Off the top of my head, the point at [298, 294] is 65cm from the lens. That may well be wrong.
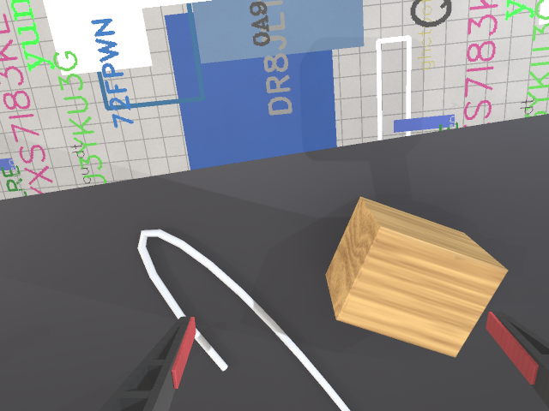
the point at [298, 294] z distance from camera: 20cm
